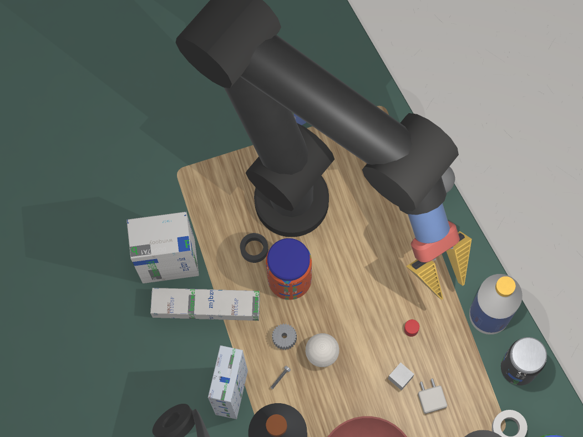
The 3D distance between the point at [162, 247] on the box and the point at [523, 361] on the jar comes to 0.6 metres.
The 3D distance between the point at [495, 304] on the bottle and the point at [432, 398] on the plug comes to 0.2 metres.
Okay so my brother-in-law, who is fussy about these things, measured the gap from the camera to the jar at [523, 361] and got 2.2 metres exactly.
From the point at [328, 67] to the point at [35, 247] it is 0.6 metres.
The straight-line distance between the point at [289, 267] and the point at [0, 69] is 0.7 metres.
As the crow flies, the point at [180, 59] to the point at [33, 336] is 0.6 metres.
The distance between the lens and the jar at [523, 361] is 2.2 metres.
